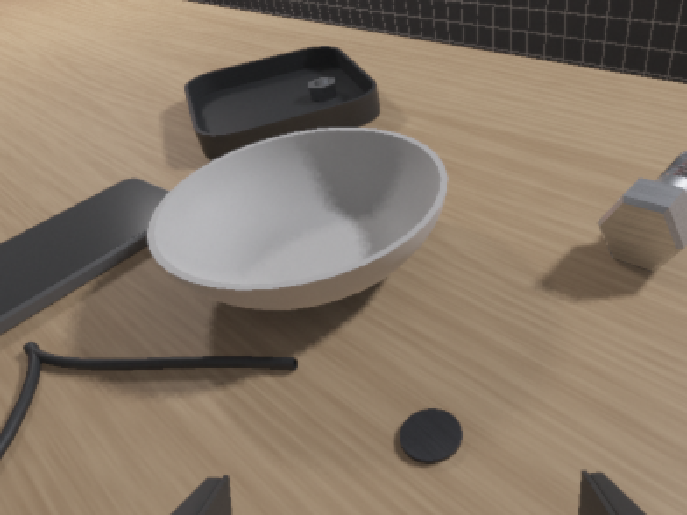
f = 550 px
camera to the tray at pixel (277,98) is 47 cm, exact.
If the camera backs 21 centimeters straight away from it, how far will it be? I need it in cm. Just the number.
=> 68
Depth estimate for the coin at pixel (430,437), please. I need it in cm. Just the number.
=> 18.2
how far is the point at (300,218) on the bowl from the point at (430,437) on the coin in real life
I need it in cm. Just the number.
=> 16.2
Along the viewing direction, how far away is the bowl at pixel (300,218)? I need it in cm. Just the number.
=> 31.2
